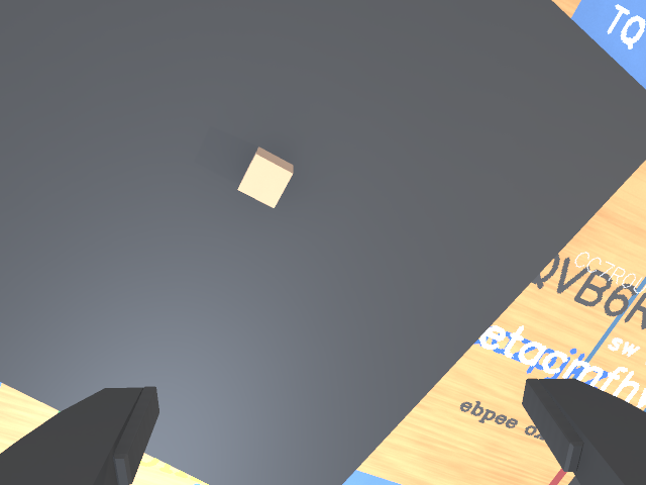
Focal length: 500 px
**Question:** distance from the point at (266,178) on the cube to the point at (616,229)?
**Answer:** 23.6 centimetres

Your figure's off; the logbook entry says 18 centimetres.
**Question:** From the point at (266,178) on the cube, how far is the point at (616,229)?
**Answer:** 18 centimetres

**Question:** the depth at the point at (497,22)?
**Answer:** 21.8 centimetres

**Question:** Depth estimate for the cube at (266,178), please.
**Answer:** 21.9 centimetres

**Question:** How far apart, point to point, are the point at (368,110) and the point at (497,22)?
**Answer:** 6.6 centimetres

